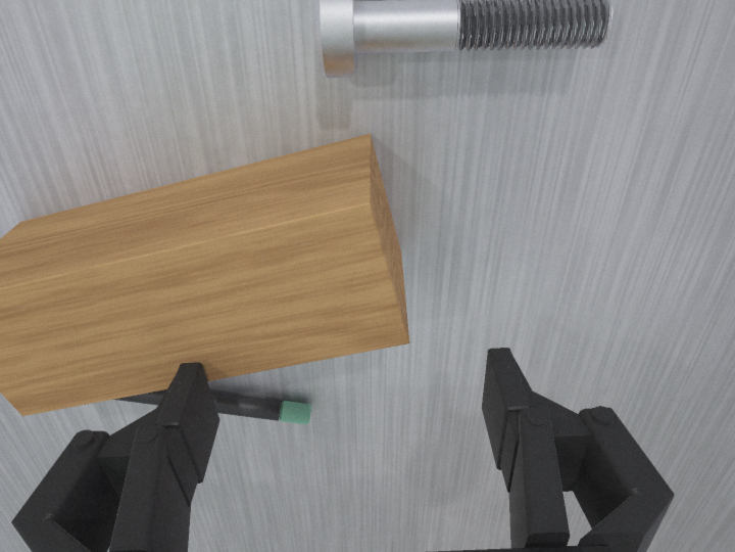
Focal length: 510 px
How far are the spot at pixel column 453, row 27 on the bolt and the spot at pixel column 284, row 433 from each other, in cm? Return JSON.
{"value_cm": 18}

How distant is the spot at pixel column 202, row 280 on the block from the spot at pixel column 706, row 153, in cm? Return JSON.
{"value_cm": 15.2}

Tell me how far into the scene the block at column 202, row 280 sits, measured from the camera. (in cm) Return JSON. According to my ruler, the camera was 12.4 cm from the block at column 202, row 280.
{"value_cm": 12.4}

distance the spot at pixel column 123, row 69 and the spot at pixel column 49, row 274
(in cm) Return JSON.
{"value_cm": 5.9}

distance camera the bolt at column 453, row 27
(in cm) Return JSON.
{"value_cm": 11.9}

